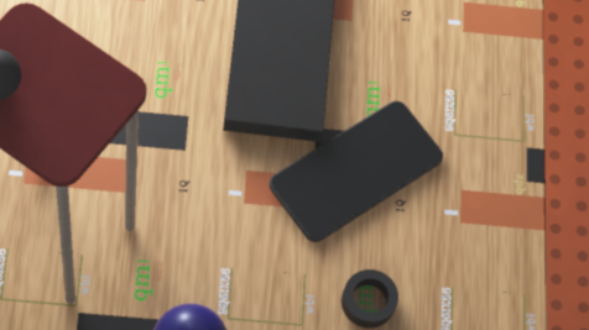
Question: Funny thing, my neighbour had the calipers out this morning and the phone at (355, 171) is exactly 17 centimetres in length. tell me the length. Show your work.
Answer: Real size ≈ 17.0 cm (as stated)
Answer: 17.0 cm
